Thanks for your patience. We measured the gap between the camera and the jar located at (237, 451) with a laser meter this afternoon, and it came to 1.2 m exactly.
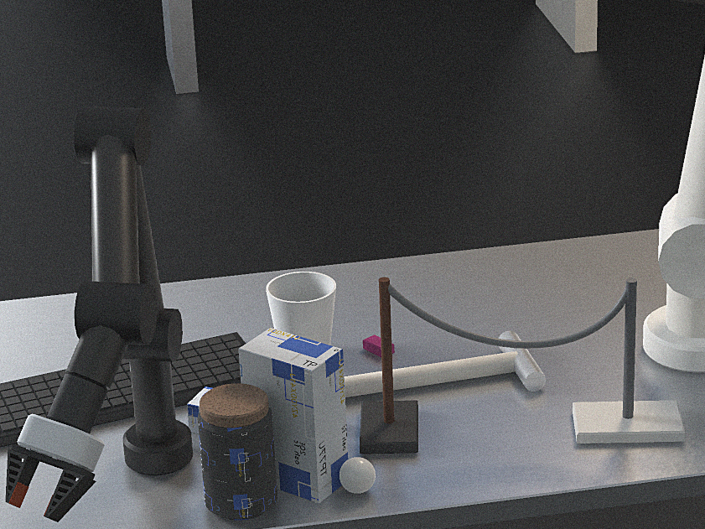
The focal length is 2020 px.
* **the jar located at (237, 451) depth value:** 1.2 m
